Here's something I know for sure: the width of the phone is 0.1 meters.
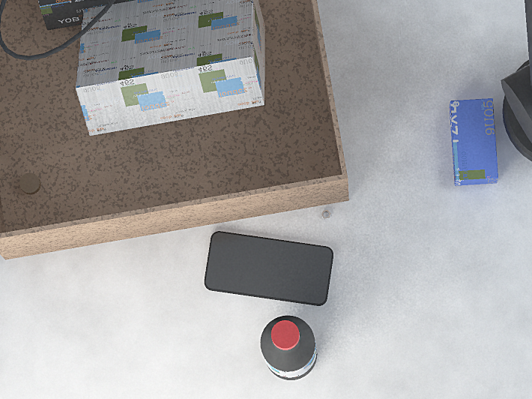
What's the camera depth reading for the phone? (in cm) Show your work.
Physical size ≈ 10.0 cm (given)
Opposite edges: (264, 298), (273, 238)
Size in pixels = √((273 − 264)² + (298 − 238)²) = 61 px
Focal length ≈ 2890 px
Depth = focal length × physical size / size in pixels = 2890 × 10.0 / 61 = 473.8 cm
